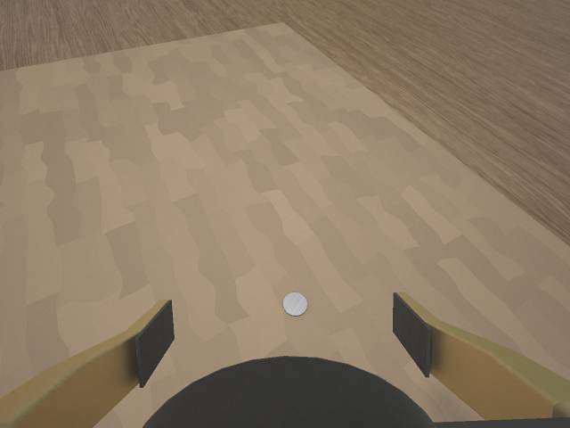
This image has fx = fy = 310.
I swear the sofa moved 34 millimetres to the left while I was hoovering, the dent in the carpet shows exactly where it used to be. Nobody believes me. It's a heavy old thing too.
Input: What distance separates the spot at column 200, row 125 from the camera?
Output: About 399 millimetres from the camera.
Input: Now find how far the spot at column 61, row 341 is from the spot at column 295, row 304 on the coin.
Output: Roughly 178 millimetres in a straight line.
